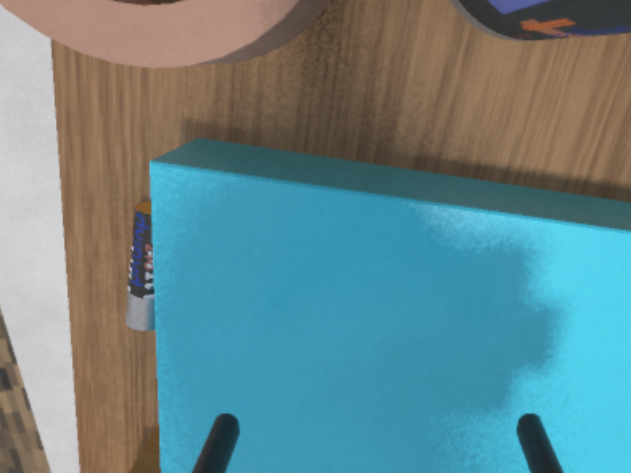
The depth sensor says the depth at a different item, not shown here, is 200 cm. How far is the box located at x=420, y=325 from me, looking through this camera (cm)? about 15.9 cm
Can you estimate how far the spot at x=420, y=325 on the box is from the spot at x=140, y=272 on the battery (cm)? about 10.8 cm
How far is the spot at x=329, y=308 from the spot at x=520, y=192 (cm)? about 8.1 cm
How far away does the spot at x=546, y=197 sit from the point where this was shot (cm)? about 17 cm
